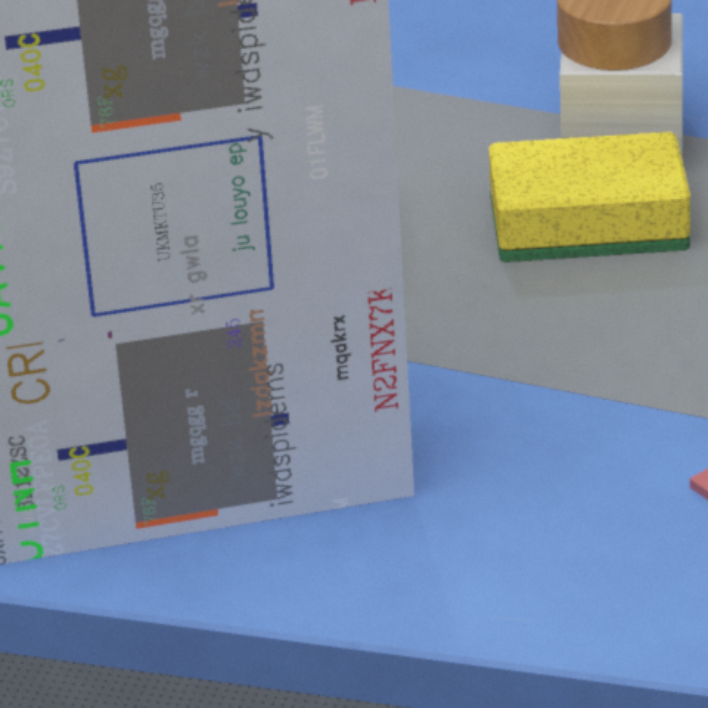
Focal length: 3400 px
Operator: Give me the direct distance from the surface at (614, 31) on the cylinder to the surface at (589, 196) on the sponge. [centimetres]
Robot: That's roughly 8 centimeters.
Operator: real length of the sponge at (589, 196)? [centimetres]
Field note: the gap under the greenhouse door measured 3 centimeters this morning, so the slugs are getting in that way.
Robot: Approximately 9 centimeters.
